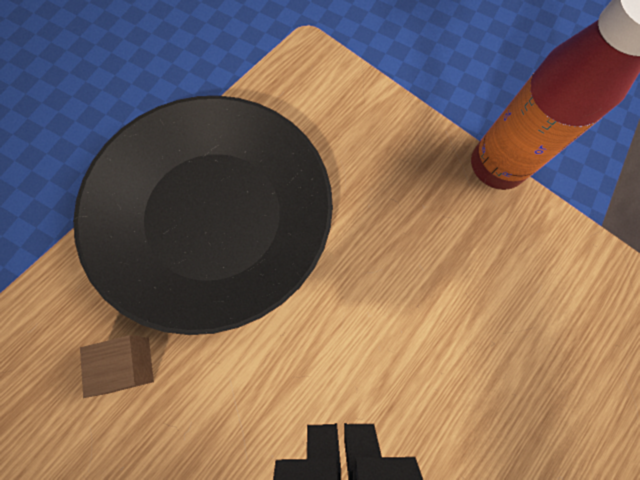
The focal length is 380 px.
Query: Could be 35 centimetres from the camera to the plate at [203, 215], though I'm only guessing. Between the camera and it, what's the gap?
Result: ~27.3 centimetres
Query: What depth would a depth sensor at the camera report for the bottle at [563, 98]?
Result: ~19.7 centimetres
